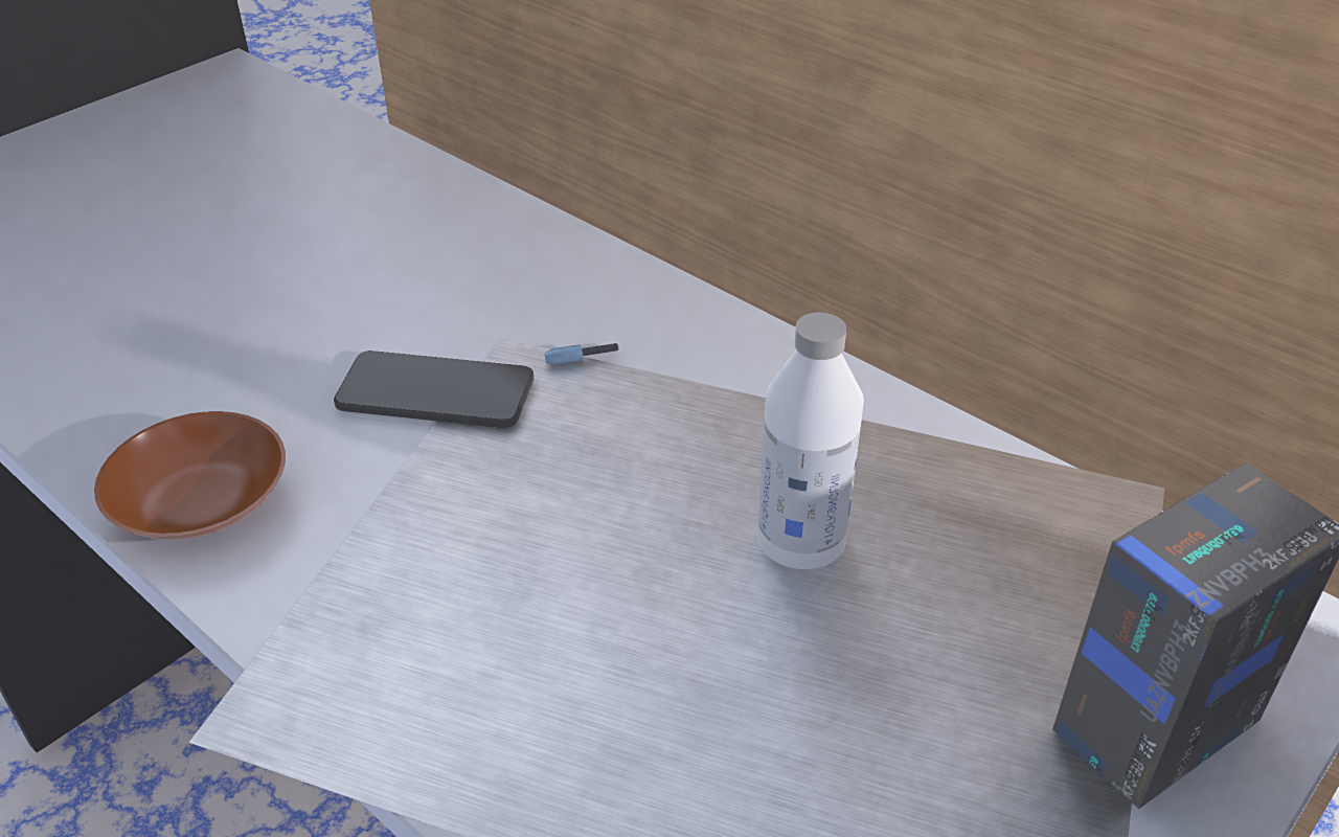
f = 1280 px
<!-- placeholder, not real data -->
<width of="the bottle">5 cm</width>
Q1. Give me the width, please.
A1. 5.9 cm

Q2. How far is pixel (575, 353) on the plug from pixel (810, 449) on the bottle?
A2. 29 cm

